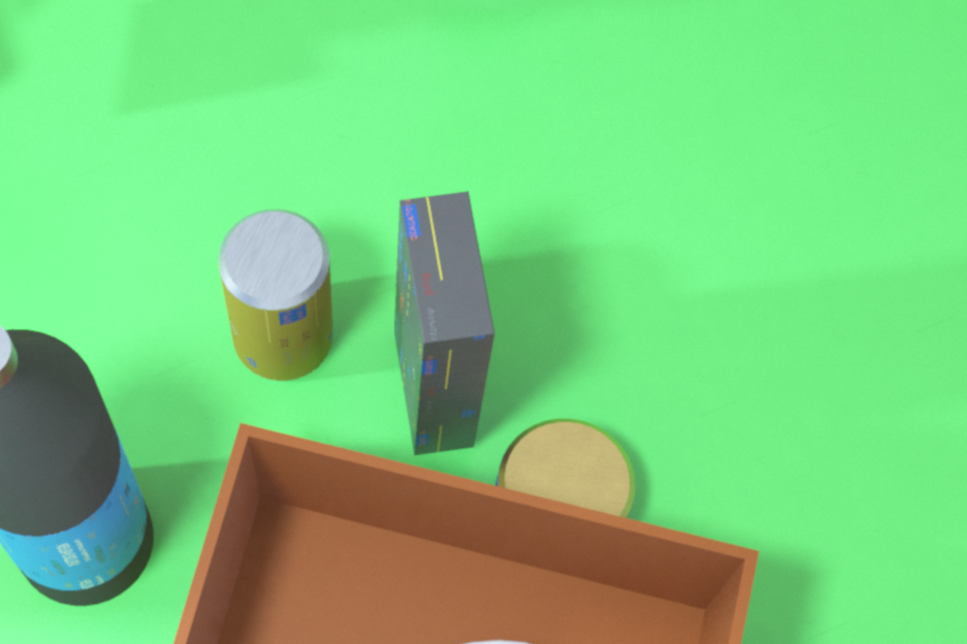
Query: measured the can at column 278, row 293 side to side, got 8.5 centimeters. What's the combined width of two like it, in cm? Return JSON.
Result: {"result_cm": 17}
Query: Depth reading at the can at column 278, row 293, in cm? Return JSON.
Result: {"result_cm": 132.6}
